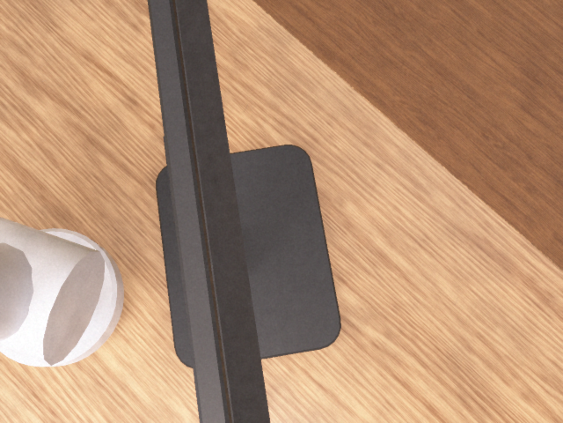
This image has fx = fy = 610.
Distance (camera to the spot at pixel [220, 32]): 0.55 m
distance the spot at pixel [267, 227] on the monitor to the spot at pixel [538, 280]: 0.224 m.
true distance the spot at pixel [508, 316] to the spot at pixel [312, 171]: 0.196 m.
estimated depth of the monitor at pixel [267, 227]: 0.497 m.
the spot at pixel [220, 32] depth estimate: 0.55 m.
